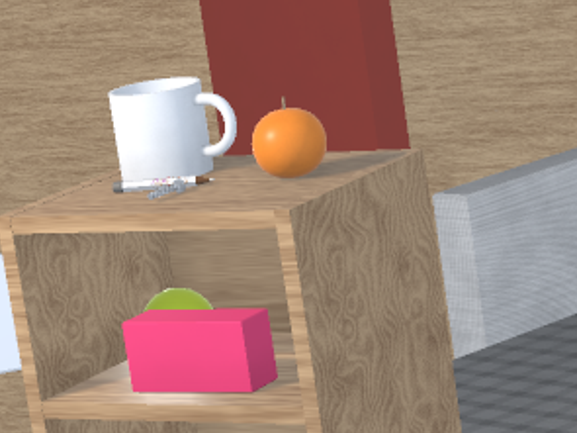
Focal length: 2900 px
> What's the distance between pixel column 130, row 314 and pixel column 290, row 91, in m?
Looks like 1.64 m.
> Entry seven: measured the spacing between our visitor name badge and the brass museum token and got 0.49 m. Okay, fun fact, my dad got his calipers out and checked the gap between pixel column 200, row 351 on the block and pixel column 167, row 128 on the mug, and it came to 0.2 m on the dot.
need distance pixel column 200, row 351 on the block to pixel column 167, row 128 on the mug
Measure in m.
Straight line: 0.2 m.
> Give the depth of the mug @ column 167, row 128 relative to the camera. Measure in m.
2.44 m from the camera.
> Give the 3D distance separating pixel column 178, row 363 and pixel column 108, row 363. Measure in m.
I get 0.14 m.
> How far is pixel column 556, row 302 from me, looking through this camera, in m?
The camera is 3.91 m from pixel column 556, row 302.
